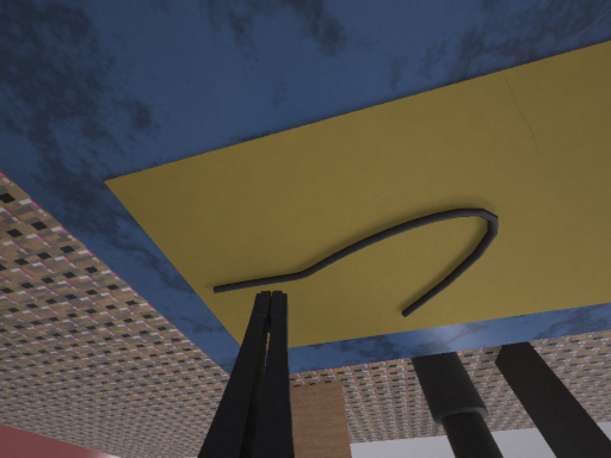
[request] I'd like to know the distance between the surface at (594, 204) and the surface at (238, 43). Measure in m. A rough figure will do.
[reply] 0.26
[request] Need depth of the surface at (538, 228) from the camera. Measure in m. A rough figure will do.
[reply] 0.18
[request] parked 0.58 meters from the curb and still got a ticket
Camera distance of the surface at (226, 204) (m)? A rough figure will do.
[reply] 0.16
